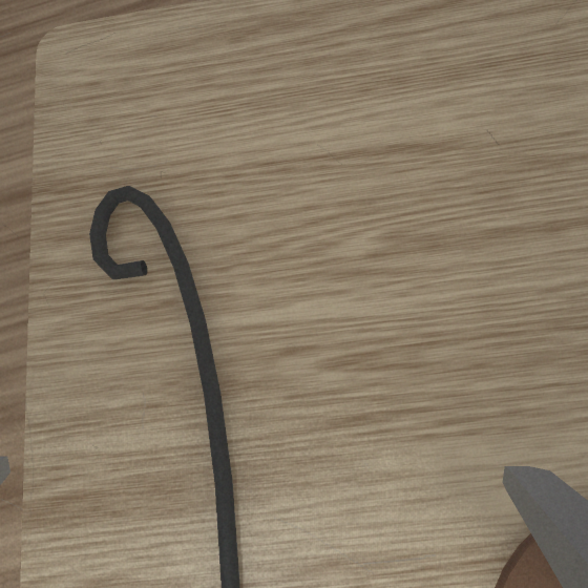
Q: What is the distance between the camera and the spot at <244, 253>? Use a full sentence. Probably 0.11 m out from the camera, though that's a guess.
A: The spot at <244, 253> has a depth from the camera of 0.14 m.
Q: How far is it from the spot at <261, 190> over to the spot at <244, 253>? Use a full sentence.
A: Measured point to point, the spot at <261, 190> and the spot at <244, 253> are 0.02 m apart.
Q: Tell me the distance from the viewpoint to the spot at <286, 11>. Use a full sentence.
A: The z-distance from the camera to the spot at <286, 11> is 0.16 m.
